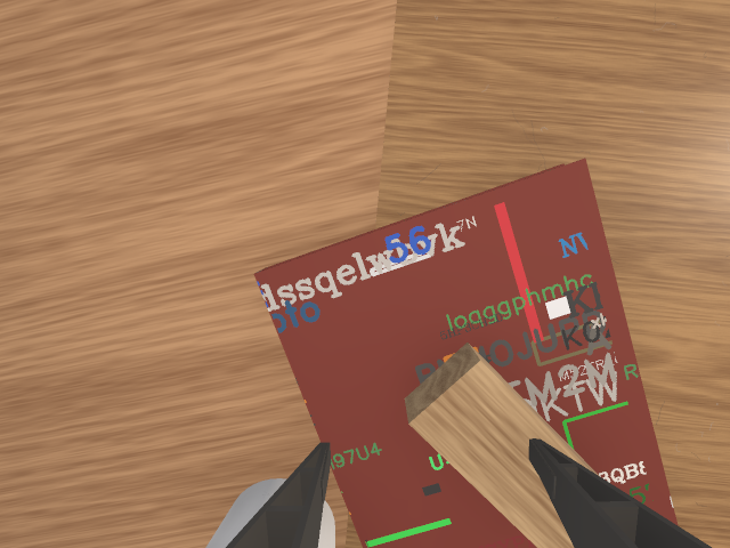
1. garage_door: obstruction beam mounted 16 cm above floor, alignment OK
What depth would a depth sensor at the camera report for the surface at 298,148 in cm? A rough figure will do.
About 16 cm.
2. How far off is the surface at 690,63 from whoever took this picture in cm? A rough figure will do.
About 15 cm.
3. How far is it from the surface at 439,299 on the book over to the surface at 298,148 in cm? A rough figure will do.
About 8 cm.
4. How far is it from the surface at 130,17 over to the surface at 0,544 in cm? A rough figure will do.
About 25 cm.
